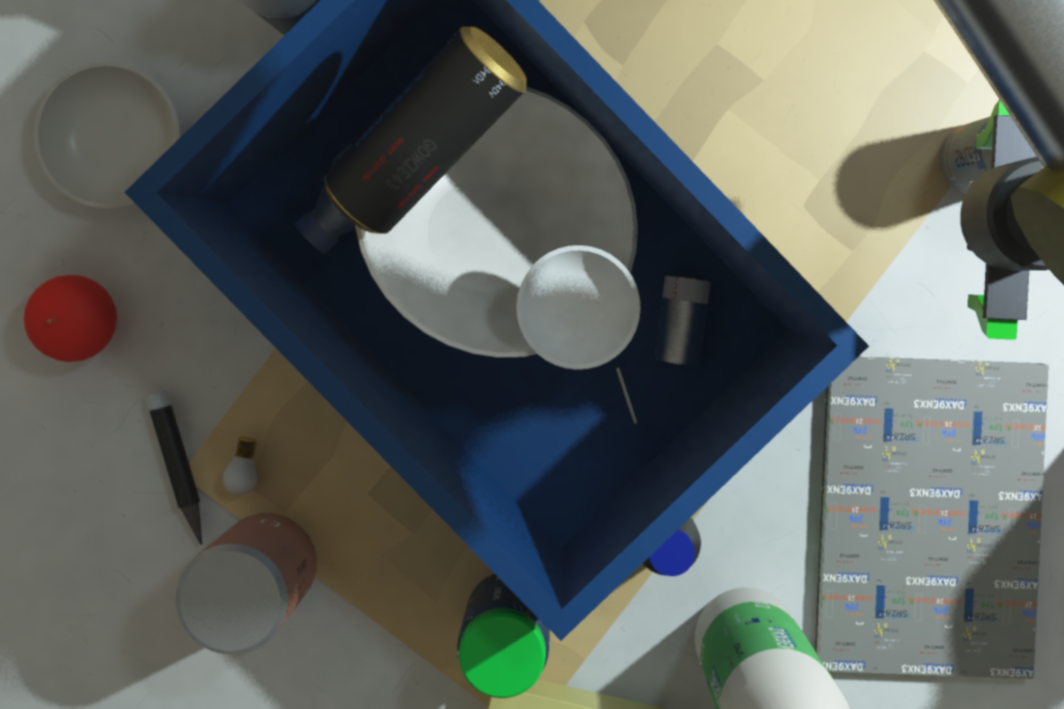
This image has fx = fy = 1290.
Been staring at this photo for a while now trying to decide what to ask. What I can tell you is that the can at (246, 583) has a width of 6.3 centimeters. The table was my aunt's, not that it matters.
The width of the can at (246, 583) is 6.3 centimeters.
